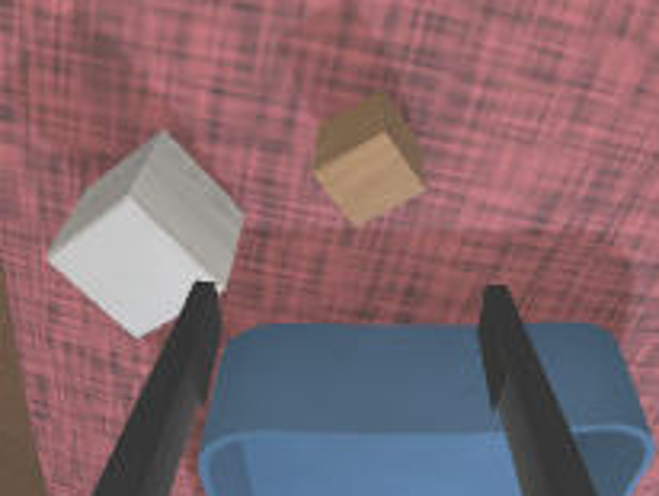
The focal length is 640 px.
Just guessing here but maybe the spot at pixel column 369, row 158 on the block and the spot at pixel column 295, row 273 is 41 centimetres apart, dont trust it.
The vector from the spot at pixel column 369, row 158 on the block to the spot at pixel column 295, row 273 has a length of 8.6 centimetres.
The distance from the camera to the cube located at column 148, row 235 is 20.1 centimetres.
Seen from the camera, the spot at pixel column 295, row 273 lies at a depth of 27 centimetres.
